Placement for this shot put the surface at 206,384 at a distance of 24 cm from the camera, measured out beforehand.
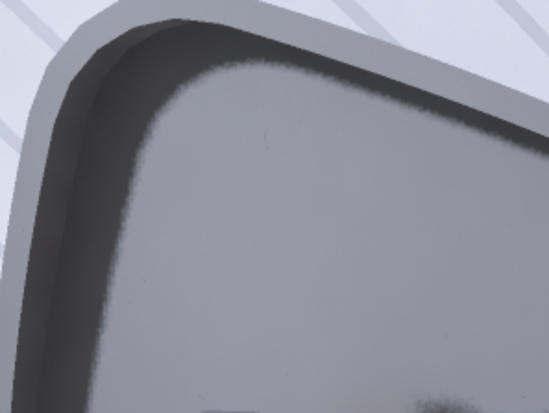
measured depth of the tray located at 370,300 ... 23 cm
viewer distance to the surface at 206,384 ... 24 cm
